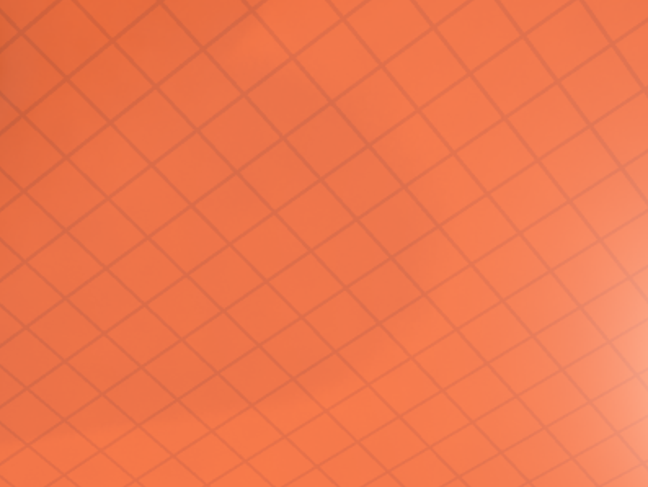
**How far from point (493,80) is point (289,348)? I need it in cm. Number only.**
7

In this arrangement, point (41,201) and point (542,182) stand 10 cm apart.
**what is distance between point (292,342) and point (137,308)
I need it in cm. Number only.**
3.4

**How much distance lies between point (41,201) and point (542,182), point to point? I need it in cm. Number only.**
10

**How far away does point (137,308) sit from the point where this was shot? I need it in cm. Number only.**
23.2

